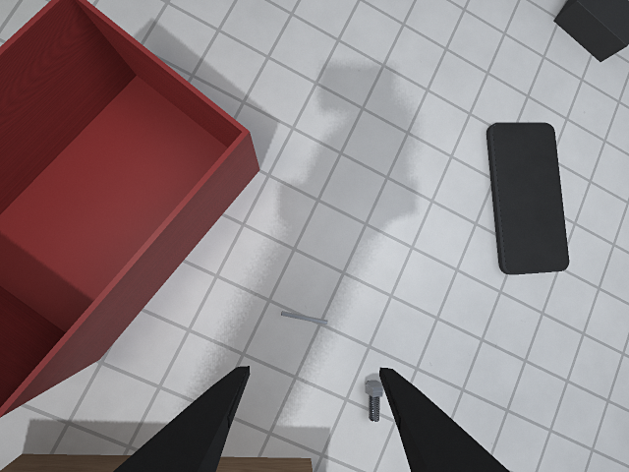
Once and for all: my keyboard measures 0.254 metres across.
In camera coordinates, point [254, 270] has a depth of 0.246 metres.
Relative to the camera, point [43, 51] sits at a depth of 0.174 metres.
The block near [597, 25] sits 0.285 metres from the camera.
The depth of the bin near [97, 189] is 0.232 metres.
